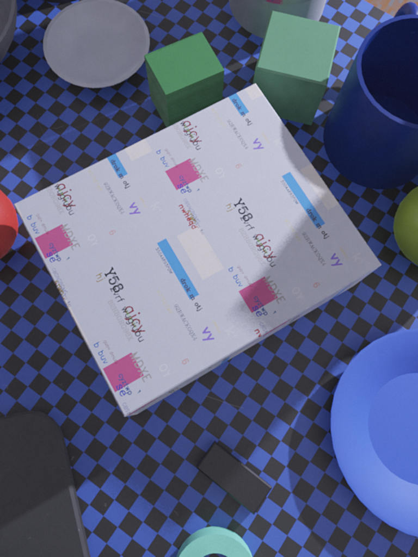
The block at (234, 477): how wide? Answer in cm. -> about 2.2 cm
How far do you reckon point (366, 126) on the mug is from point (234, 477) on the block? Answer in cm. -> about 26 cm
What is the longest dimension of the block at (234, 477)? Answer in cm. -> about 5 cm
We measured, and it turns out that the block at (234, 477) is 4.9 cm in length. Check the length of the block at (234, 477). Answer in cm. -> 4.9 cm
